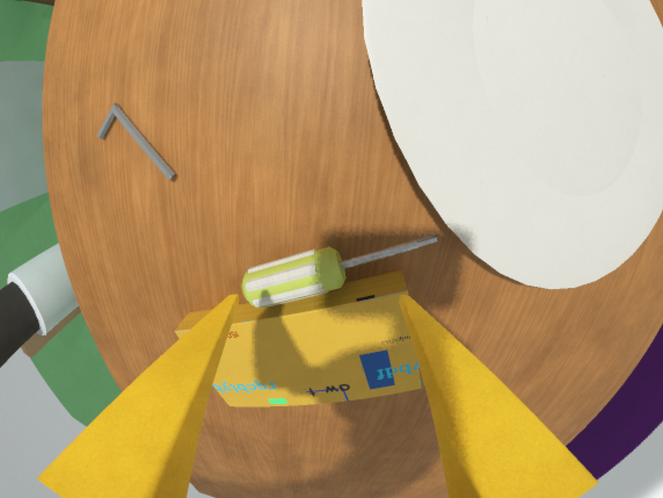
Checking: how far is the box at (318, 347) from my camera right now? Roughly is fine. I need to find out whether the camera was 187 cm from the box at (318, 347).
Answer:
14 cm
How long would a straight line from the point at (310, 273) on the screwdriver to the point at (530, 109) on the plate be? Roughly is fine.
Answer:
14 cm
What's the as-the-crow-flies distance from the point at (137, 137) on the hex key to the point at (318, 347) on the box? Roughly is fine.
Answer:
16 cm
